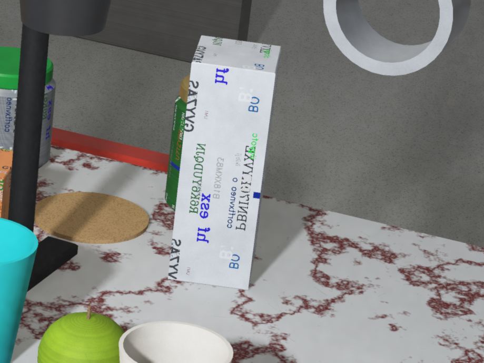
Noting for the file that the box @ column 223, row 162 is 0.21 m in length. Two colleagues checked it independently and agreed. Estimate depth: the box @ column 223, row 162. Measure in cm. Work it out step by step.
True size ≈ 21.0 cm (your figure)
Edge pixels: (207, 283), (238, 40)
Apparent size = √((238 − 207)² + (283 − 40)²) = 245 px
Focal length ≈ 1840 px
Distance from the camera = focal length × true size ÷ apparent size = 1840 × 21.0 ÷ 245 = 157.7 cm
